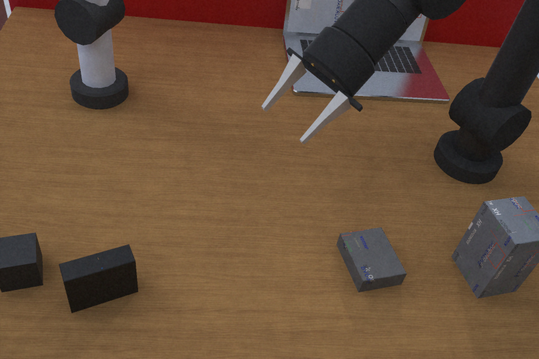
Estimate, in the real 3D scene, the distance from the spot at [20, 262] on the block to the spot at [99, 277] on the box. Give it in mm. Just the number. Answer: 104
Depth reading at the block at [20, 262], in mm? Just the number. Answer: 663
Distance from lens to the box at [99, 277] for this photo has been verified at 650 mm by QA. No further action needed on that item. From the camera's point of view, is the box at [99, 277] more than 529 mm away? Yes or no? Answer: Yes.
